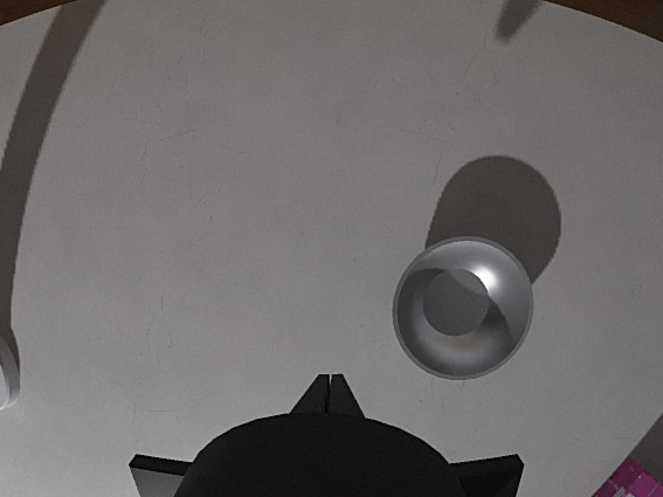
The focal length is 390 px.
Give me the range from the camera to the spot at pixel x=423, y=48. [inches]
10.2 inches

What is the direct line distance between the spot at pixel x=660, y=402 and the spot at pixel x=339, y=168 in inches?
13.7 inches

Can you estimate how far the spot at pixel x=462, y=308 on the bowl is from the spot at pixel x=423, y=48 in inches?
7.5 inches

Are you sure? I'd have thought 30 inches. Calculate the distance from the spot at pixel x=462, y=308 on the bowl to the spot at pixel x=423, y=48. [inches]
7.5 inches

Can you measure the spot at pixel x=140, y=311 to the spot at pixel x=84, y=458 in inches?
7.6 inches

